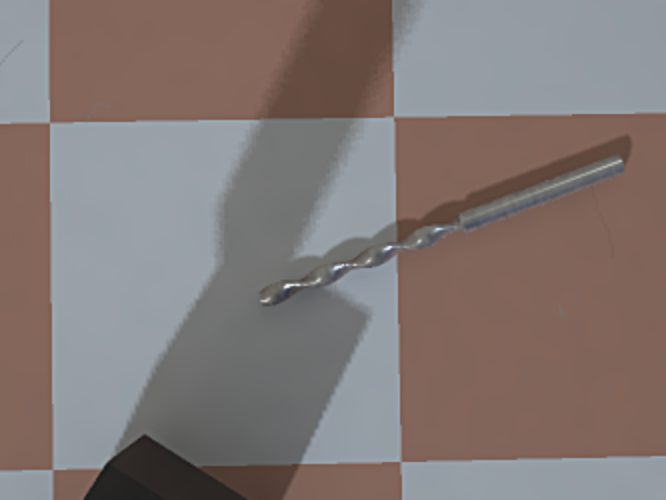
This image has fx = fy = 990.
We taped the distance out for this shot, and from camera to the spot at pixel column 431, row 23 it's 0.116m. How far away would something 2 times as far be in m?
0.232m

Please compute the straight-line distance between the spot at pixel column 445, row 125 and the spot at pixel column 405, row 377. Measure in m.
roughly 0.03m

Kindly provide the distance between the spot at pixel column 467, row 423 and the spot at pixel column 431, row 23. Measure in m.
roughly 0.047m

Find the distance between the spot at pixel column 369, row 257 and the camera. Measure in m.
roughly 0.114m

